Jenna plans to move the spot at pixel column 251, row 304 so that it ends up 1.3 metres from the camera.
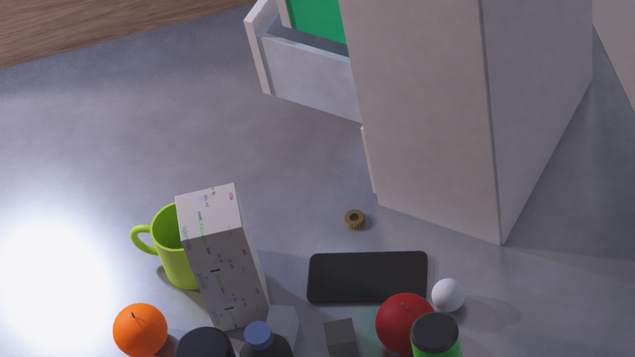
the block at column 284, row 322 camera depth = 1.72 metres
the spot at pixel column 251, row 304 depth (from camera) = 1.74 metres
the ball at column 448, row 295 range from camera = 1.71 metres
